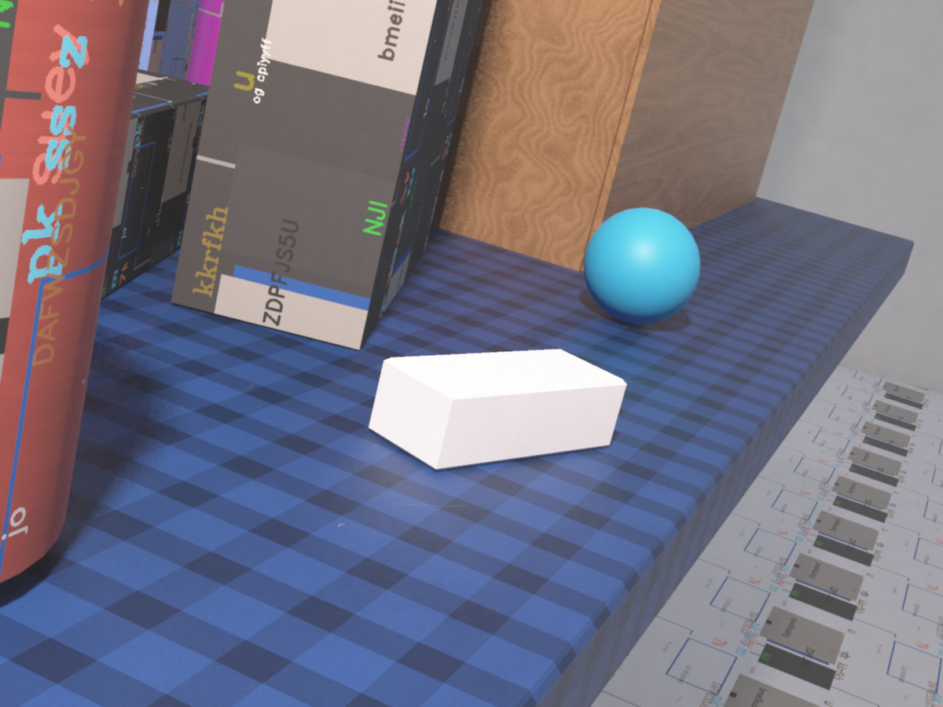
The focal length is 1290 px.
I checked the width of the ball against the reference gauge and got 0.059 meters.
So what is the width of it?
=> I'll go with the given 0.059 meters.
